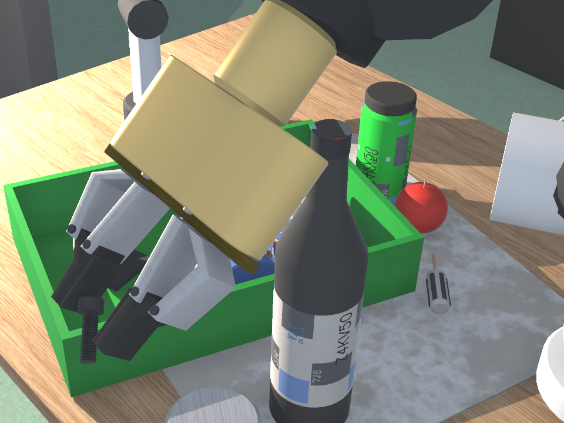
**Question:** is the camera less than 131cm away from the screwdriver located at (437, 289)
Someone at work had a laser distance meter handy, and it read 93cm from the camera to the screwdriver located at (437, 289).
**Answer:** yes

